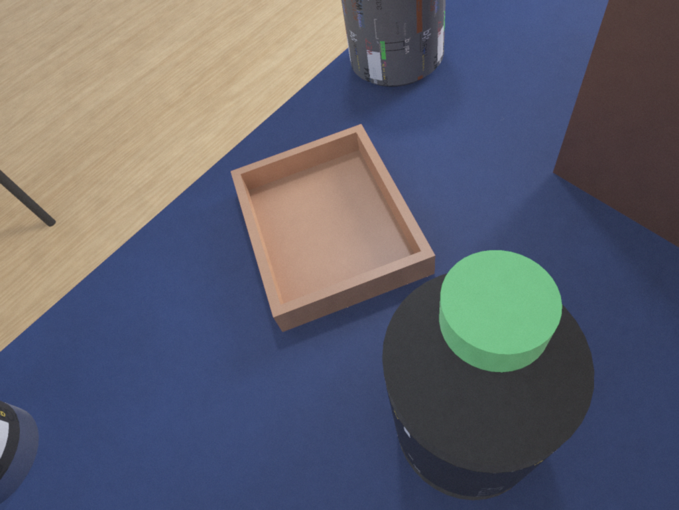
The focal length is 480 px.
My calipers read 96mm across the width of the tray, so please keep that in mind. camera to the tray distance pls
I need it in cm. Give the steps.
Physical span: about 9.6 cm (as stated)
Edges: (254, 252), (401, 196)
Span in the image = sqrt((401 - 254)^2 + (252 - 196)^2) = 157 px
Distance from the camera = focal length * physical span / span in the image = 480 * 9.6 / 157 = 29.4 cm
